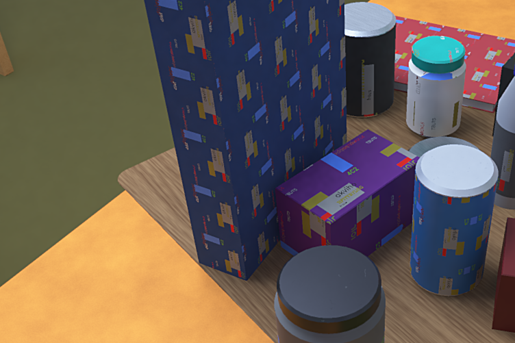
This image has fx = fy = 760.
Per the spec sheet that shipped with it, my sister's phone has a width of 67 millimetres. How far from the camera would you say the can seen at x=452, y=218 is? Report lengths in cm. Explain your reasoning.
True size ≈ 6.3 cm
Opposite edges: (413, 214), (490, 225)
Size in the image = sqrt((490 - 413)^2 + (225 - 214)^2) = 78 px
Depth = focal length * true size / size in the image = 760 * 6.3 / 78 = 61.4 cm
